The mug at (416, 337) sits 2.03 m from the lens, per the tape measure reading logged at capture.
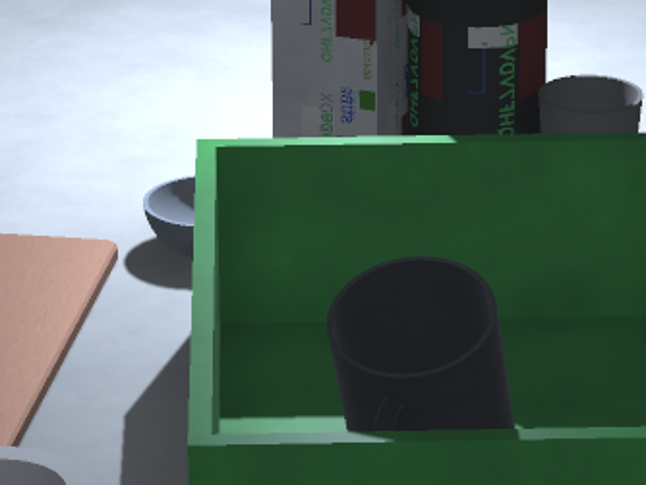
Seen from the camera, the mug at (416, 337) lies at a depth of 2.03 m.
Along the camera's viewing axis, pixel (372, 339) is 2.02 m out.
